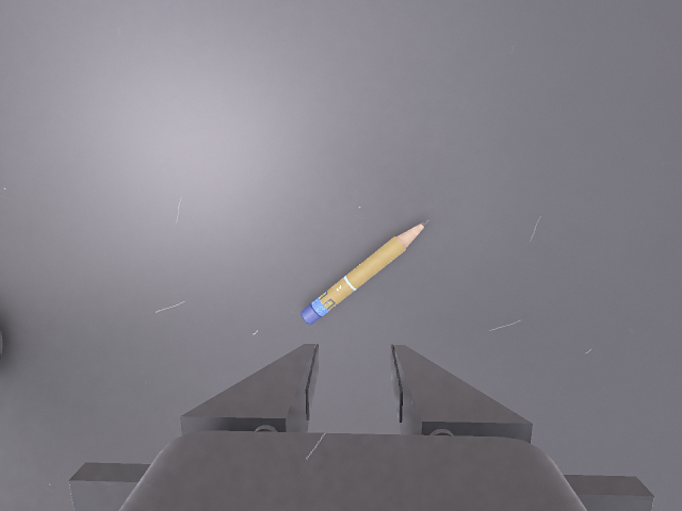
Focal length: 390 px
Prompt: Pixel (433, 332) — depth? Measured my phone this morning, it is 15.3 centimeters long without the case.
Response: Roughly 26.5 centimeters.

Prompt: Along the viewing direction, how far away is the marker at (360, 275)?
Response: About 24.5 centimeters from the camera.

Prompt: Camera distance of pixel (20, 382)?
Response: About 28.2 centimeters from the camera.

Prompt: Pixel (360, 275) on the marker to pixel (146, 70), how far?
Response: My estimate is 17.8 centimeters.

